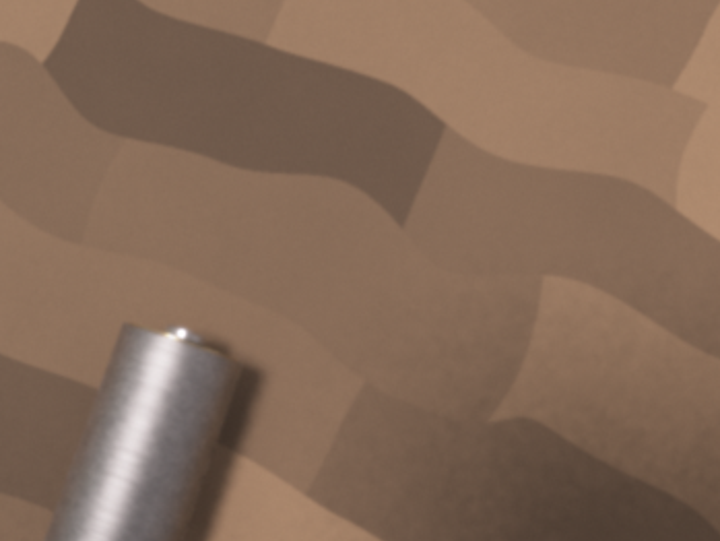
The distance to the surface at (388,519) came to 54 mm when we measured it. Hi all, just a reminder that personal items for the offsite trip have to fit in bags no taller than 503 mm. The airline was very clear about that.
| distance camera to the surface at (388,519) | 54 mm |
